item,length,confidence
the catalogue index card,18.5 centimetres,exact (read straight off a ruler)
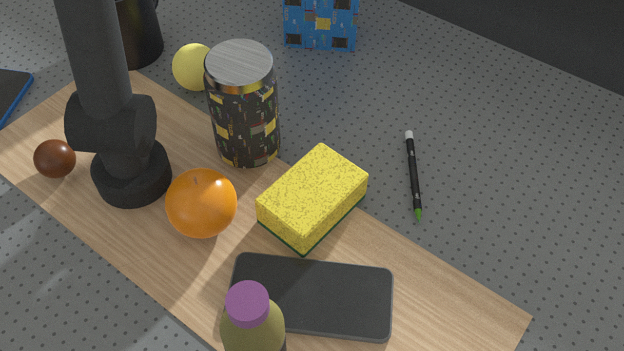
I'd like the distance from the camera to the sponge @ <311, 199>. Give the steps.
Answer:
True size ≈ 10.9 cm
Endpoints: (273, 234), (347, 160)
Apparent size = √((347 - 273)² + (234 - 160)²) = 105 px
Focal length ≈ 560 px
Depth = focal length × true size / apparent size = 560 × 10.9 / 105 = 58.1 cm
